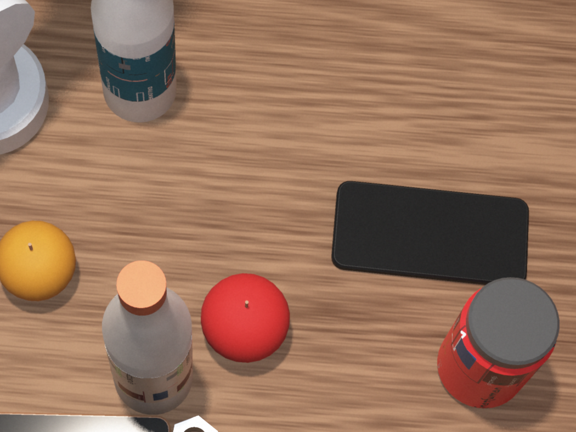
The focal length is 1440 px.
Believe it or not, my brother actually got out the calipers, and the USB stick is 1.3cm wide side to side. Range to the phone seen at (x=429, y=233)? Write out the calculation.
Physical span ≈ 7.3 cm
Edge pixels: (427, 278), (436, 189)
Span in pixels = √((436 − 427)² + (278 − 189)²) = 89 px
Distance from the camera = focal length × physical span / span in pixels = 1440 × 7.3 / 89 = 118.1 cm
